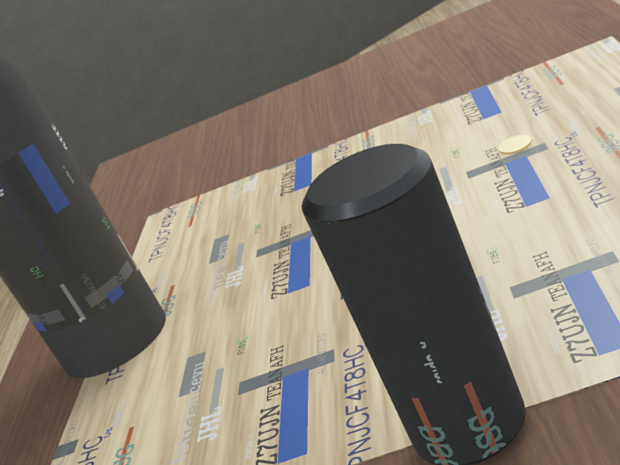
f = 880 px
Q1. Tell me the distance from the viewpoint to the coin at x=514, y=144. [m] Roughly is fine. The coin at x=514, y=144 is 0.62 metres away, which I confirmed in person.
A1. 0.62 metres

